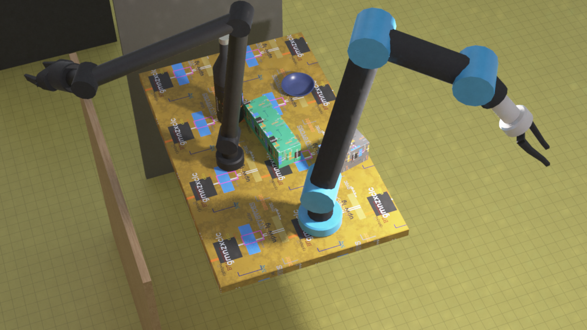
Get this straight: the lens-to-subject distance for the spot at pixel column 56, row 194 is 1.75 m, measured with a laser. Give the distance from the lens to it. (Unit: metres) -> 1.75
